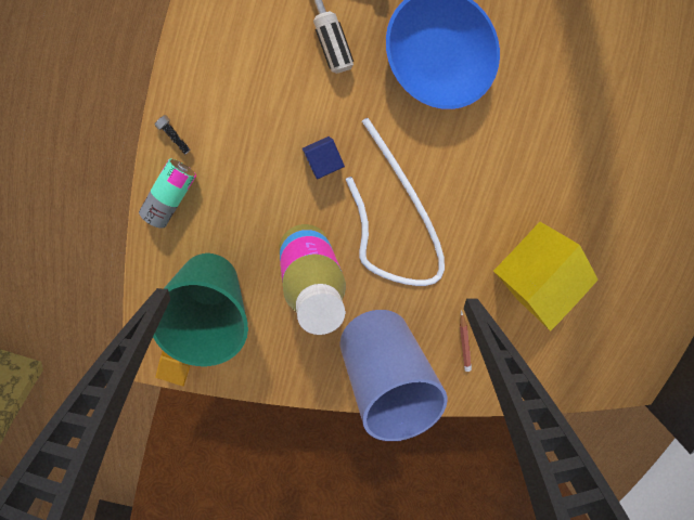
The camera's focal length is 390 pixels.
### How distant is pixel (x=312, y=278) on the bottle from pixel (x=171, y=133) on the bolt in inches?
6.2 in

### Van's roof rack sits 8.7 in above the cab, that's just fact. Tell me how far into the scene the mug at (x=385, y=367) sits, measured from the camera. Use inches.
12.1 in

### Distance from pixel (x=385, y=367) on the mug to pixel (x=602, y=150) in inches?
13 in

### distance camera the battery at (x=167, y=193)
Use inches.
10.8 in

